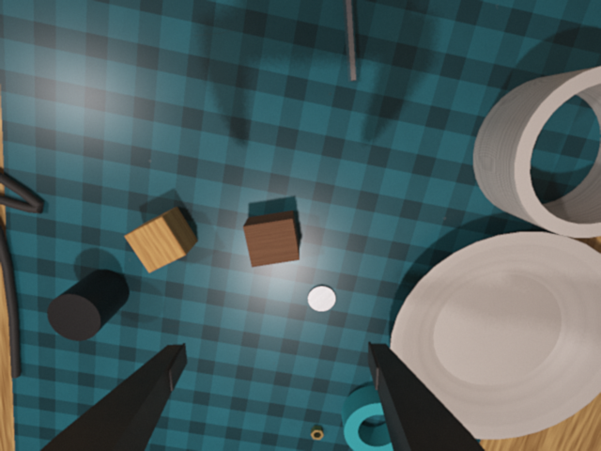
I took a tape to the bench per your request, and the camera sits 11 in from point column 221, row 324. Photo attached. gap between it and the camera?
11 in

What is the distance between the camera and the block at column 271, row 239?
9 in

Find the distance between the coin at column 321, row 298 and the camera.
11 in

